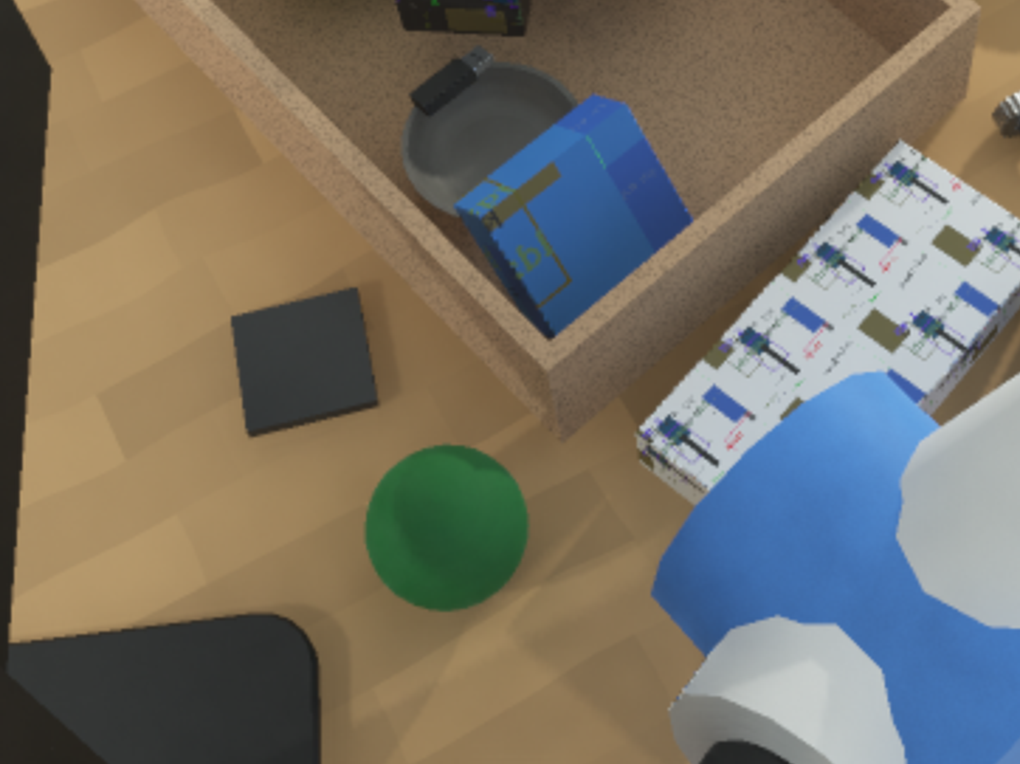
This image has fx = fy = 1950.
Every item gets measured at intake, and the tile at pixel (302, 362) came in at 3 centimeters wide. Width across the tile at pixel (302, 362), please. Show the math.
Real span = 3.0 cm (as stated)
Answer: 3.0 cm
